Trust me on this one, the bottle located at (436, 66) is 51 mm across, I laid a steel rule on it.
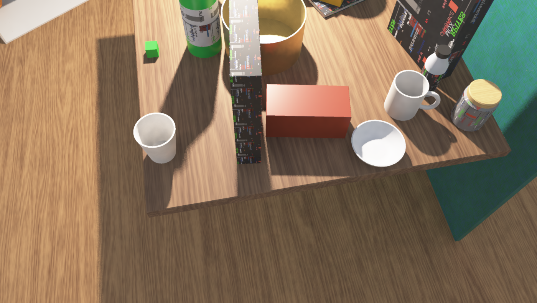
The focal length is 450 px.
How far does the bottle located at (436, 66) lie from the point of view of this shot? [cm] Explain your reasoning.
Actual size = 5.1 cm (from the question)
Edges: (426, 61), (445, 72)
Apparent size = √((445 − 426)² + (72 − 61)²) = 22 px
Distance from the camera = focal length × actual size ÷ apparent size = 450 × 5.1 ÷ 22 = 104.3 cm
